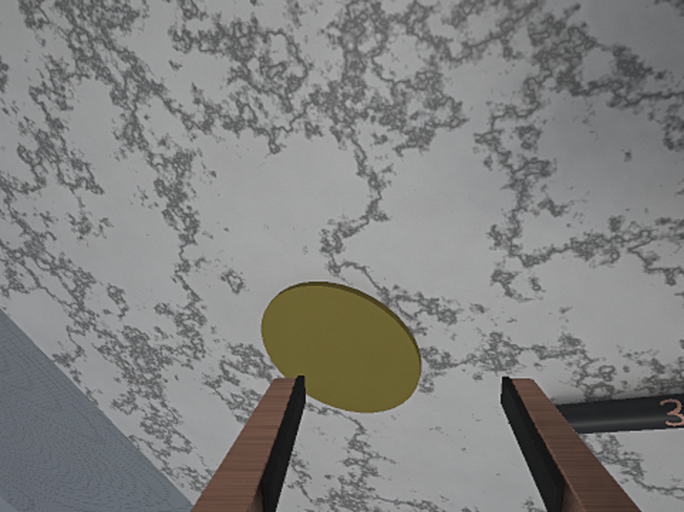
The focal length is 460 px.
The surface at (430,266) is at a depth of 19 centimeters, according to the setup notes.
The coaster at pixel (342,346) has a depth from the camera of 23.1 centimeters.
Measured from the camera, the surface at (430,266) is 19 centimeters away.
